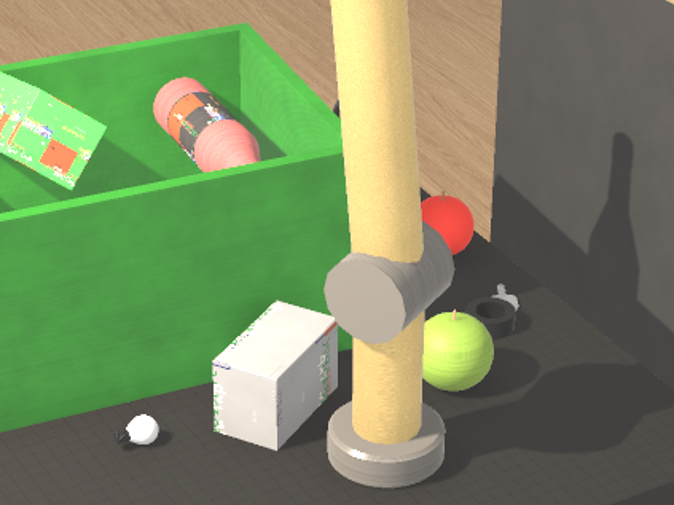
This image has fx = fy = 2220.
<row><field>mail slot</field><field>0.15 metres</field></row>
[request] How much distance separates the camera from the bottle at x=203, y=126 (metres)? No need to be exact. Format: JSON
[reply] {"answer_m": 2.2}
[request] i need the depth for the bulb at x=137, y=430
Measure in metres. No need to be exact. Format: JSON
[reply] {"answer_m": 2}
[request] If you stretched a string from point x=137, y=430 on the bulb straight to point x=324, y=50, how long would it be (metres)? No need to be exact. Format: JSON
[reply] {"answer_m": 2.4}
